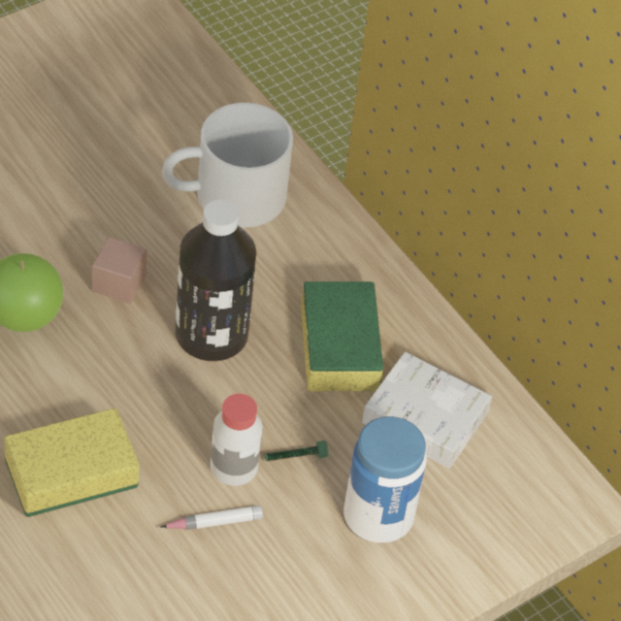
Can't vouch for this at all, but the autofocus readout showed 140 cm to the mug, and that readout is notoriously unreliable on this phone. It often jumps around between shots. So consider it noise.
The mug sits 219 cm from the camera.
